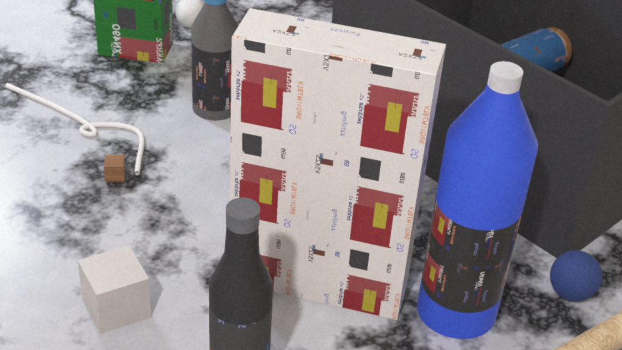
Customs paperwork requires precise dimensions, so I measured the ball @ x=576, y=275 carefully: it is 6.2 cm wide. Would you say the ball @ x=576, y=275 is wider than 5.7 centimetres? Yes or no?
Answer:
yes
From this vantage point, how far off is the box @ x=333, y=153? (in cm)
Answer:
about 117.6 centimetres
